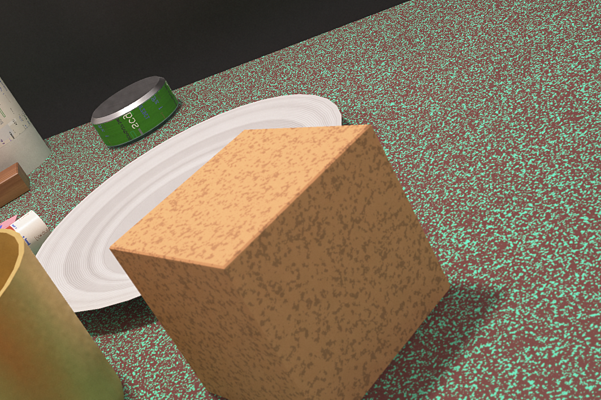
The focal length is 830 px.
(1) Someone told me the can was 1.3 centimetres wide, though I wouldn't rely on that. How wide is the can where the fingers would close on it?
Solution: Around 8.2 centimetres
